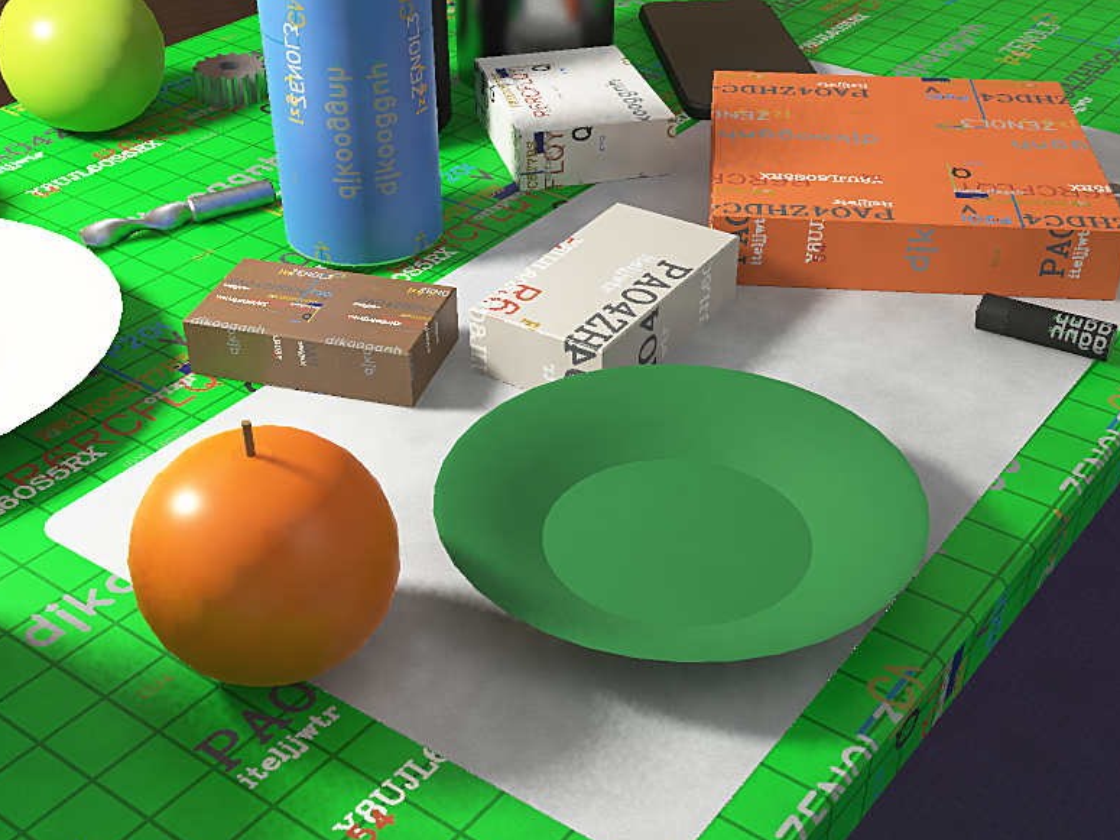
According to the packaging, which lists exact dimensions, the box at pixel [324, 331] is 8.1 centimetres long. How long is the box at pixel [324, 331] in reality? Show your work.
Physical span = 8.1 cm (given)
So the length is 8.1 cm.
